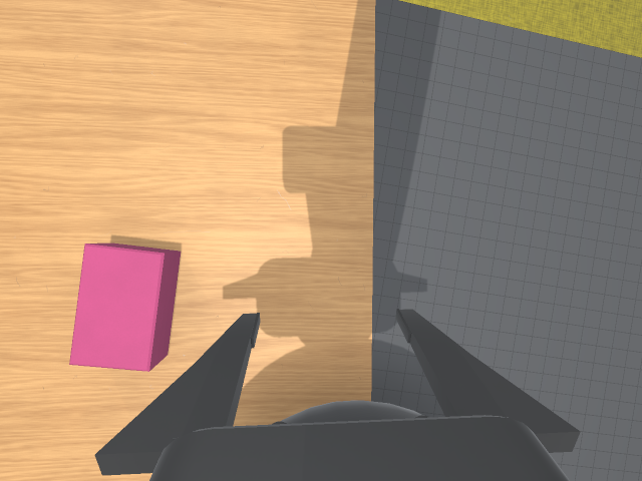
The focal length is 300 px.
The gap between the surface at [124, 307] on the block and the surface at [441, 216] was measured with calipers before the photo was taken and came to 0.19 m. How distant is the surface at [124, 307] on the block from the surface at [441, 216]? 0.19 m.
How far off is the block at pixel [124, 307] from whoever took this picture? ~0.154 m.
